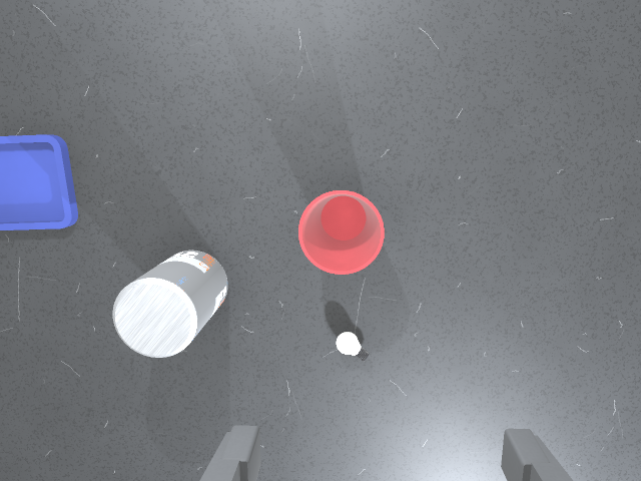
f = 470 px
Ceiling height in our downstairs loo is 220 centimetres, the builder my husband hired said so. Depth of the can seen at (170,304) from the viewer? 41.4 centimetres
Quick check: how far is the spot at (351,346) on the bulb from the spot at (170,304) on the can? 19.3 centimetres
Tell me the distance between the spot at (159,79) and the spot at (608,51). 44.2 centimetres
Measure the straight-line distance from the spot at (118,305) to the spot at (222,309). 13.2 centimetres
